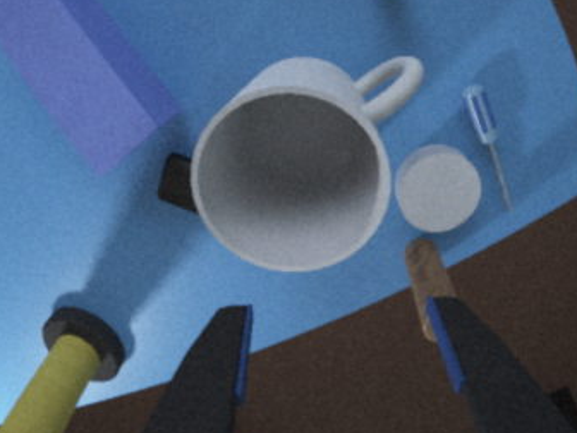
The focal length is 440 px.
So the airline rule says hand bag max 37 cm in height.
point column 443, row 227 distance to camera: 29.4 cm.
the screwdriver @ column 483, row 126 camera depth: 26.3 cm.
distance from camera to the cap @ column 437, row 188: 28.1 cm.
